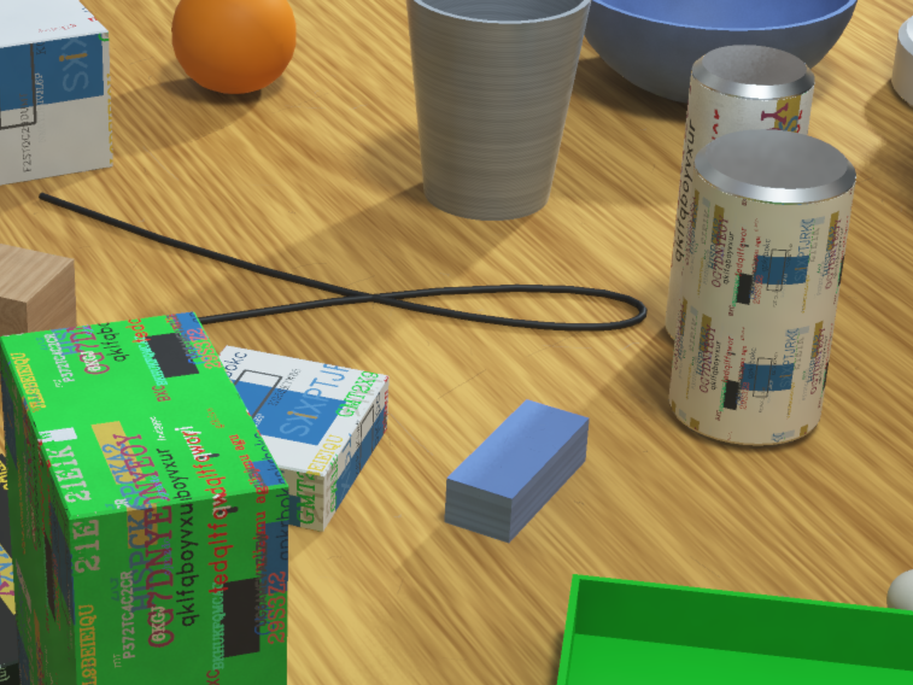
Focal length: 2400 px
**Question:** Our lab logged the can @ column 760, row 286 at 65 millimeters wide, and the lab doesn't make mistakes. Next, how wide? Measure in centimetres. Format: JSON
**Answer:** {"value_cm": 6.5}

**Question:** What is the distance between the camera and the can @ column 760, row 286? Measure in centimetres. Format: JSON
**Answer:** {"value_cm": 98.5}

